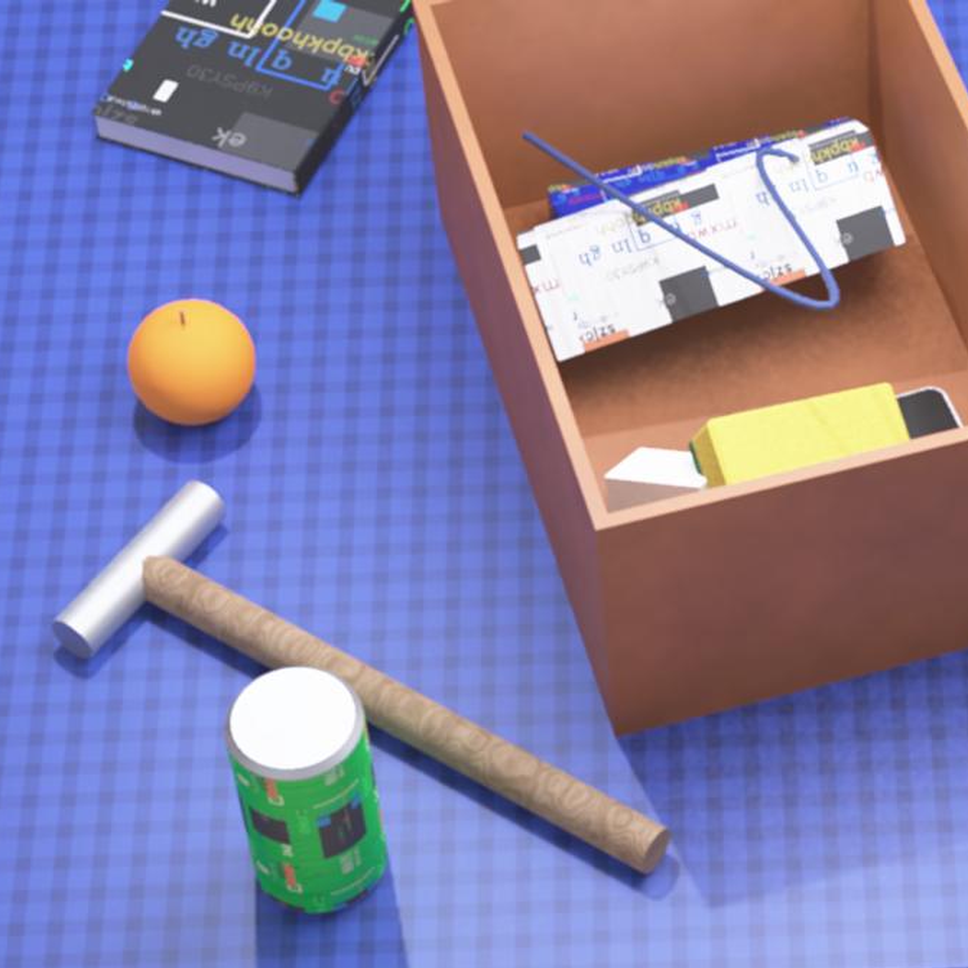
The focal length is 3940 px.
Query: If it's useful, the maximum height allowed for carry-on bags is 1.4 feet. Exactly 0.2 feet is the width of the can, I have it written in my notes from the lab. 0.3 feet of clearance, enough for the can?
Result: Yes.
